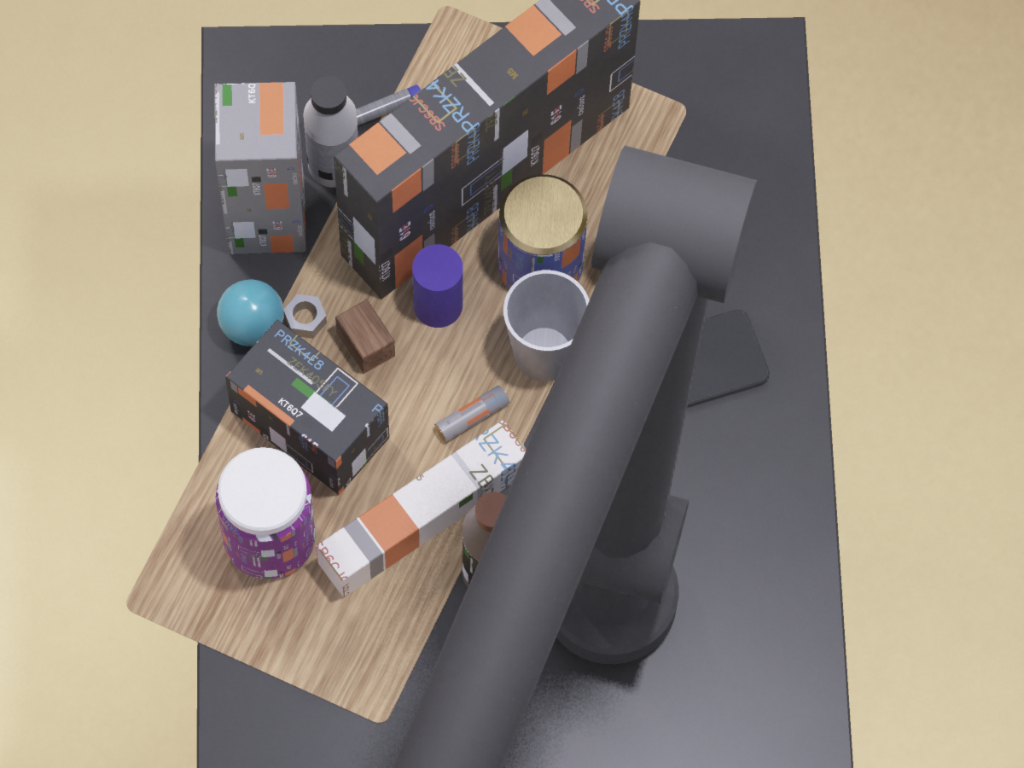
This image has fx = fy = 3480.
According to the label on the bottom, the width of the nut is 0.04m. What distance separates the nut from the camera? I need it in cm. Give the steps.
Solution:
Physical span = 4.0 cm (given)
Edges: (290, 301), (321, 328)
Span in the image = sqrt((321 - 290)**2 + (328 - 301)**2) = 41 px
Depth = focal length * physical span / span in the image = 3480 * 4.0 / 41 = 339.5 cm
